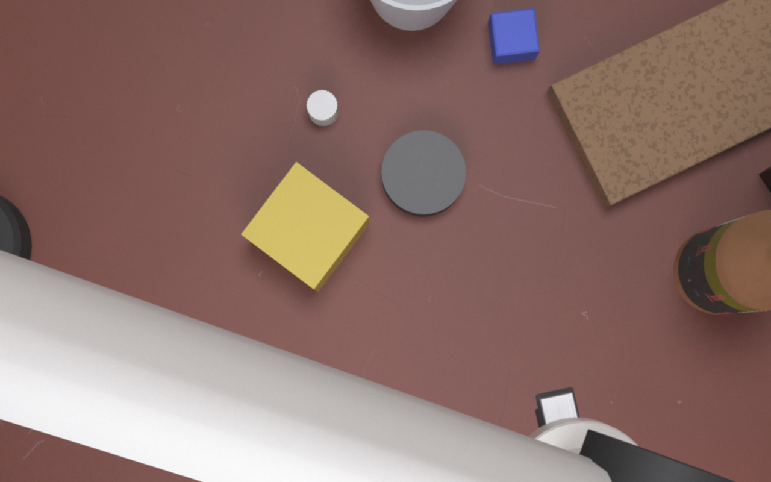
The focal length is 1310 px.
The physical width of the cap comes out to 0.8 inches.
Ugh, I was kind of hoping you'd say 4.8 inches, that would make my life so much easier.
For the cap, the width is 0.8 inches.
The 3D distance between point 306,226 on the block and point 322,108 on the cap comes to 3.6 inches.
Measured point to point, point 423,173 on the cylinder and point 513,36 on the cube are 4.4 inches apart.
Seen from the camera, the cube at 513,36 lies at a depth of 35 inches.
